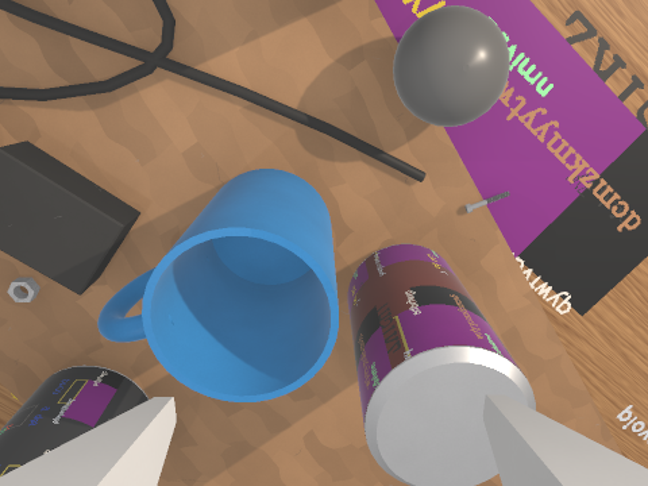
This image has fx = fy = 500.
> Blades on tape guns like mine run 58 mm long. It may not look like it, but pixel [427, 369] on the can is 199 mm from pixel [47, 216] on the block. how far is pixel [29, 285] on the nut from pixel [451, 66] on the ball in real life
253 mm
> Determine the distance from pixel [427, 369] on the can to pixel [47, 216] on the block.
199 mm
